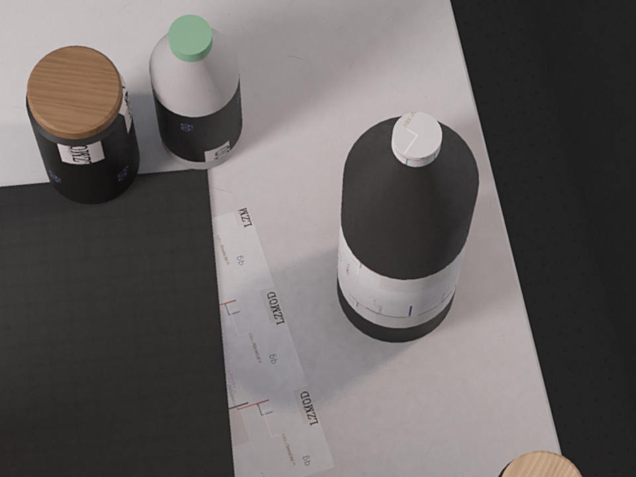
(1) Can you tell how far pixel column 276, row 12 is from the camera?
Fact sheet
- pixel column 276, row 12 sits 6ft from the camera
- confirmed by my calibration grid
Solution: 6ft.
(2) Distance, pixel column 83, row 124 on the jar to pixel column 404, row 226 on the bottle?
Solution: 1ft.
